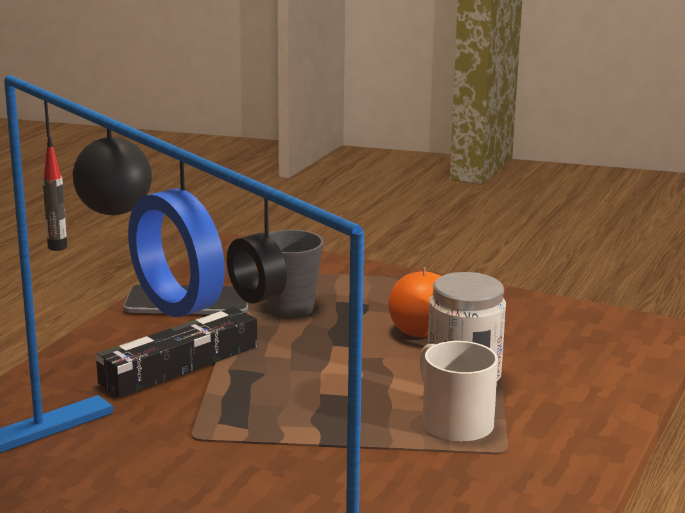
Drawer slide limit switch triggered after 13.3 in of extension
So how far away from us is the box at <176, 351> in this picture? Approx. 58.4 in.
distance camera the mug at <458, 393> Approx. 53.1 in.
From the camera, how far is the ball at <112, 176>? Approx. 43.1 in.
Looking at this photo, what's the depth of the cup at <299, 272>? Approx. 63.5 in.
